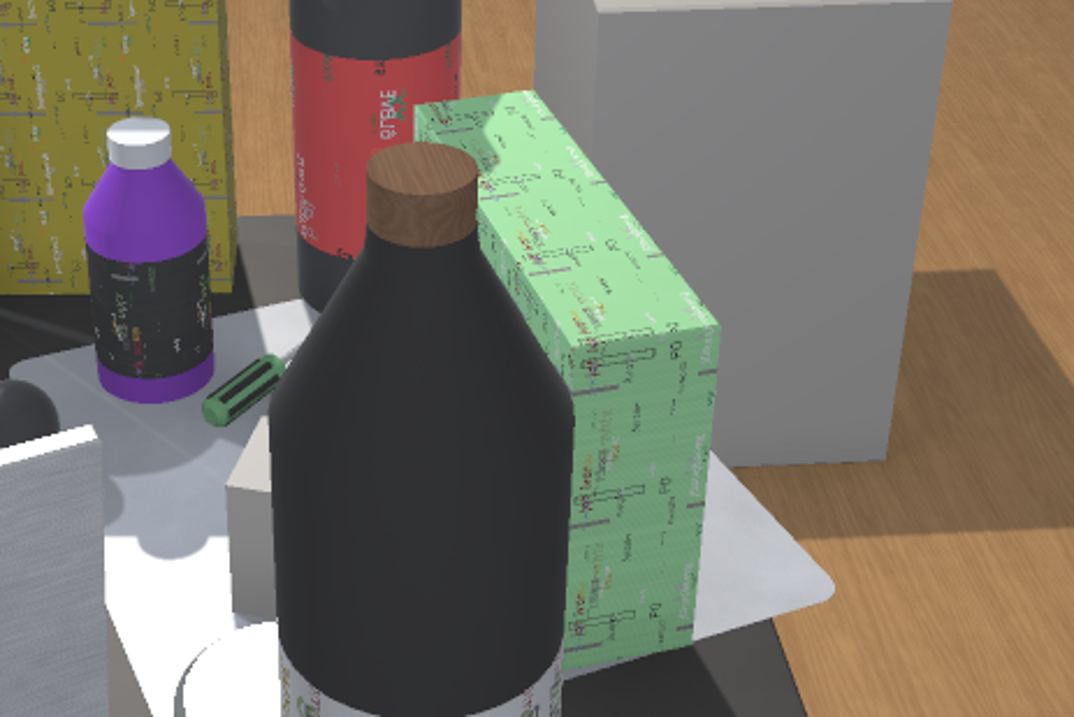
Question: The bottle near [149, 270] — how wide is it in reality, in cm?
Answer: The bottle near [149, 270] has a width of 5.7 cm.

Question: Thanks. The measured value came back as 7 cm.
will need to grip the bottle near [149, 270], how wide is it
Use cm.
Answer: Measured across, the bottle near [149, 270] comes to 7 cm.

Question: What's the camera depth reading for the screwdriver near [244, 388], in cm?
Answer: Along the camera's viewing axis, the screwdriver near [244, 388] is 114.7 cm out.

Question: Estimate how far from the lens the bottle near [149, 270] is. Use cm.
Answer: The bottle near [149, 270] sits 112 cm from the camera.

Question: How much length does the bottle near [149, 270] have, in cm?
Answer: The span of the bottle near [149, 270] along its longest direction is 17.7 cm.

